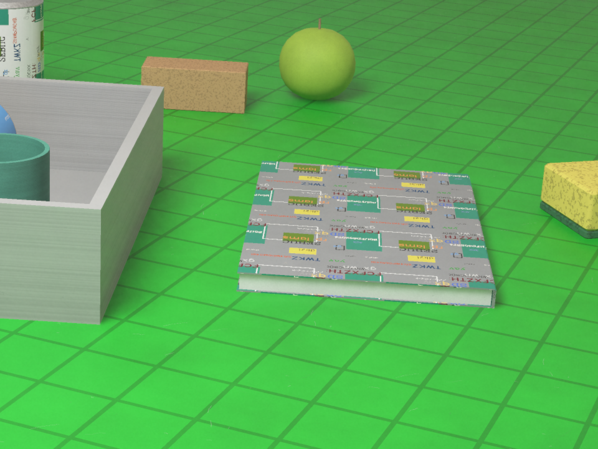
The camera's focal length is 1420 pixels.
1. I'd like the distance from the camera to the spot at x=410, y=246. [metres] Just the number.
0.999
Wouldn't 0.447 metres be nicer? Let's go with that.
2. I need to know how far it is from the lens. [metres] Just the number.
0.999
